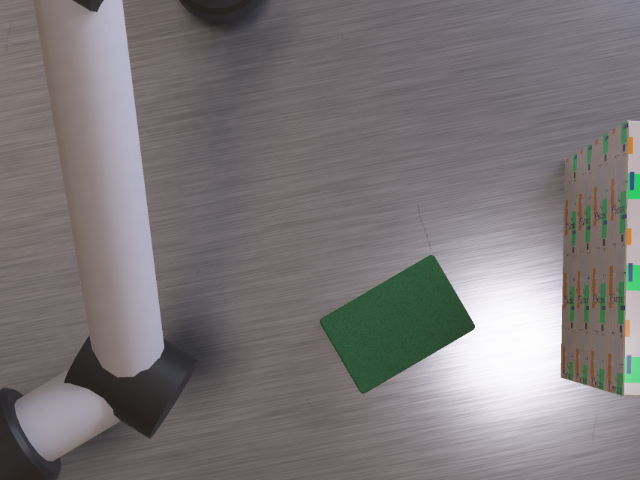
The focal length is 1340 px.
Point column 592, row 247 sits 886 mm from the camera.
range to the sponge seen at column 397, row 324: 959 mm
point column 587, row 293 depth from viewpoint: 897 mm
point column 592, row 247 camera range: 886 mm
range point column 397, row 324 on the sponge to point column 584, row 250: 144 mm
